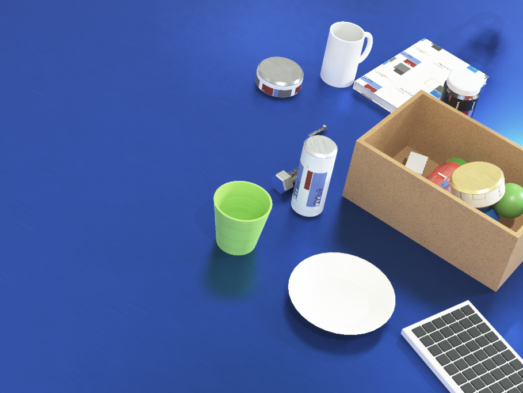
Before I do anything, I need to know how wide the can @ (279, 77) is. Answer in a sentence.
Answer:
I'd estimate 0.08 m.
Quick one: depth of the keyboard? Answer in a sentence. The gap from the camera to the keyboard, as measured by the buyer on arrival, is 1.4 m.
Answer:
I'll go with the given 1.4 m.
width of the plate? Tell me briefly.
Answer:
0.15 m
